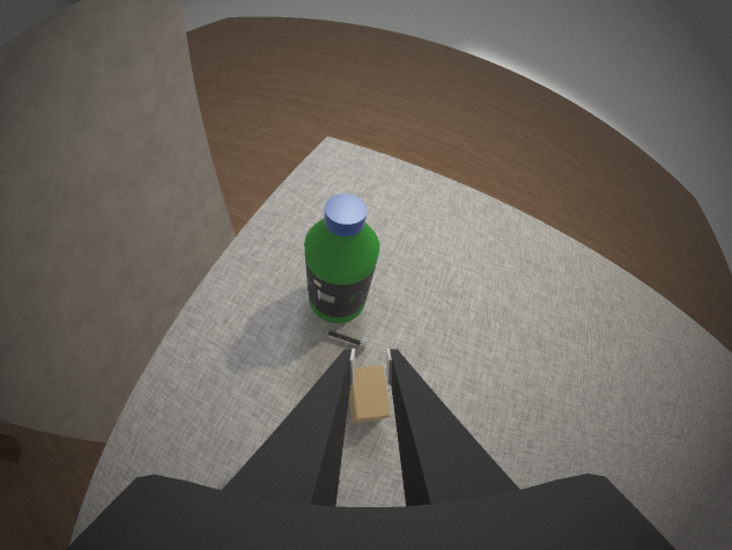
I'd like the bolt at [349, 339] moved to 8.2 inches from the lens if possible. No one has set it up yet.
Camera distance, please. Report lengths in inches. 11.2
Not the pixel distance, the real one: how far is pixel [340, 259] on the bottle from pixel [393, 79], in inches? 99.1
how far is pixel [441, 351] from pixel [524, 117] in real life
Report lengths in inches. 107.9
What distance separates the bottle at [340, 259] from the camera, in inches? 8.6
